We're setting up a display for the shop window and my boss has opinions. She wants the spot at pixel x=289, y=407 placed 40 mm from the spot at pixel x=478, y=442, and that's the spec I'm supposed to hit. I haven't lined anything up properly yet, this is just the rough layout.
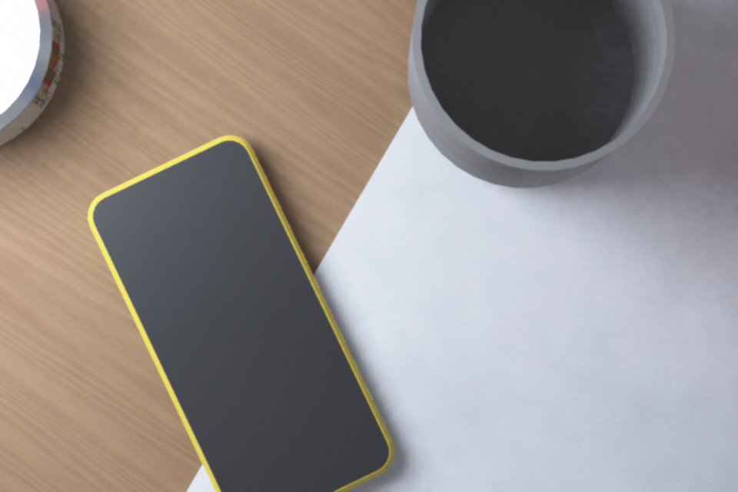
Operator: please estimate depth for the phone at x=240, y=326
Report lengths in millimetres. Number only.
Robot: 684
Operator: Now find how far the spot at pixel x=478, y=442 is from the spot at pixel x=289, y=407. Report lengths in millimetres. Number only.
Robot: 75
